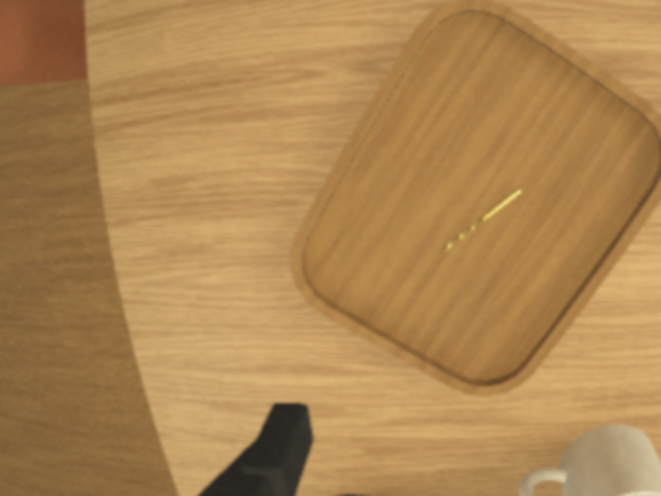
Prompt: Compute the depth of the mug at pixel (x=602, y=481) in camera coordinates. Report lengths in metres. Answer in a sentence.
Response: The camera is separated from the mug at pixel (x=602, y=481) by 0.316m.

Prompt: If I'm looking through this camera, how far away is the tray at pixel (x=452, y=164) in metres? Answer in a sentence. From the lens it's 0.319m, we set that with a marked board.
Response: The scene depth at the tray at pixel (x=452, y=164) is 0.319m.

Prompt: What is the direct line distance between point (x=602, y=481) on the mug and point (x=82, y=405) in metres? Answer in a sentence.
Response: Between point (x=602, y=481) on the mug and point (x=82, y=405), the distance is 1.61m.

